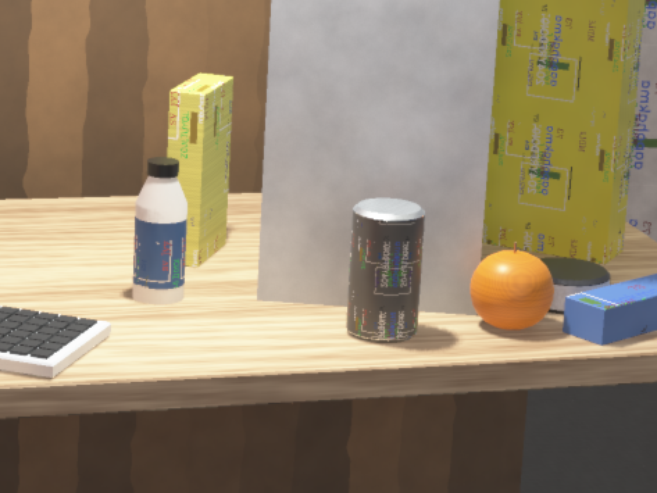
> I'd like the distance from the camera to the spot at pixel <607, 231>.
The spot at pixel <607, 231> is at a depth of 2.51 metres.
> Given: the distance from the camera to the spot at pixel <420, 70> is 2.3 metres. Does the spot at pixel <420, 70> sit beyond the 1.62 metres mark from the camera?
yes
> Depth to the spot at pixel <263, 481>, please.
The camera is separated from the spot at pixel <263, 481> by 2.99 metres.
